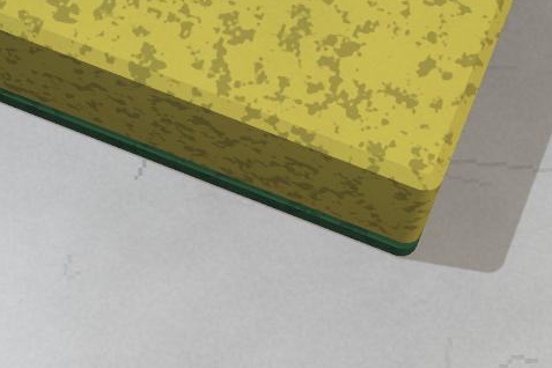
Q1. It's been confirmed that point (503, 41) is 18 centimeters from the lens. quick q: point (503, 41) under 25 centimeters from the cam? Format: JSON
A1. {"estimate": true}

